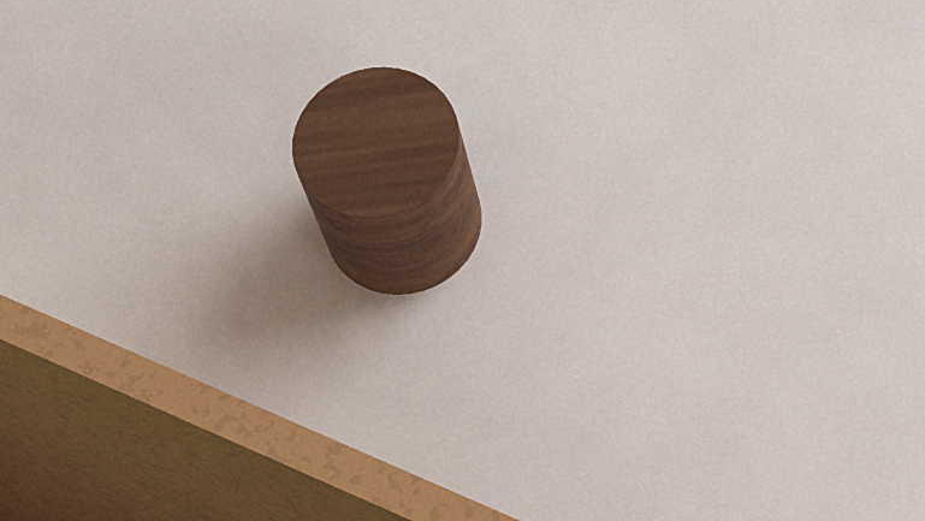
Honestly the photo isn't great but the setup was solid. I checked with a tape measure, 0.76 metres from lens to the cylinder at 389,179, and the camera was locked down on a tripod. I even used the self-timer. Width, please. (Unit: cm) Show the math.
Distance = 76.0 cm (from the question)
Edges: (313, 211), (464, 150)
Size in the image = √((464 − 313)² + (211 − 150)²) = 163 px
Focal length ≈ 2430 px
Real size = distance × size in the image / focal length = 76.0 × 163 / 2430 = 5.1 cm
